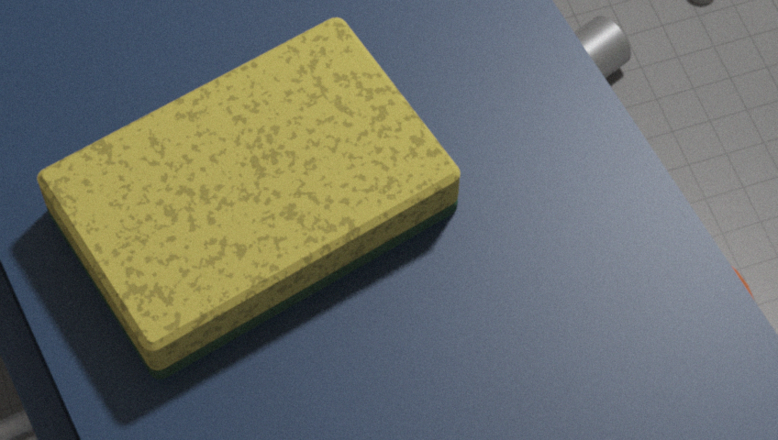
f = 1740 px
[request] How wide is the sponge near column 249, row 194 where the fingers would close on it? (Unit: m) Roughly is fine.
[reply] 0.08
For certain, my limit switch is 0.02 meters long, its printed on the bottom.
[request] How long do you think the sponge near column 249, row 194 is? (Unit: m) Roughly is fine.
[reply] 0.12
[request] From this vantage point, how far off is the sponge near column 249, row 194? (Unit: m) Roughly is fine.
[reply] 0.54
